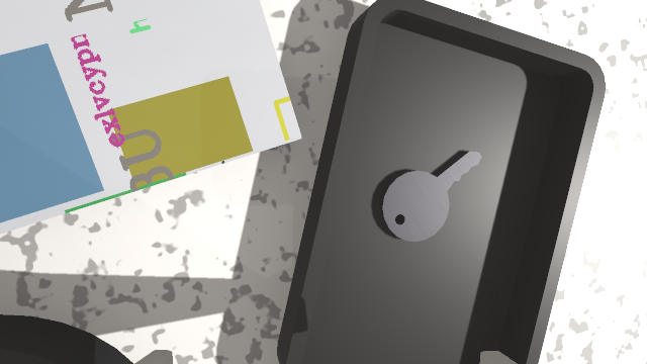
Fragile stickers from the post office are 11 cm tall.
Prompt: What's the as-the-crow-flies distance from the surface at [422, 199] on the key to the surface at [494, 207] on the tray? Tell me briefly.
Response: Close to 3.4 cm.

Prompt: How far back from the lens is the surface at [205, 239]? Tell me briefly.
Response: Depth: 16.1 cm.

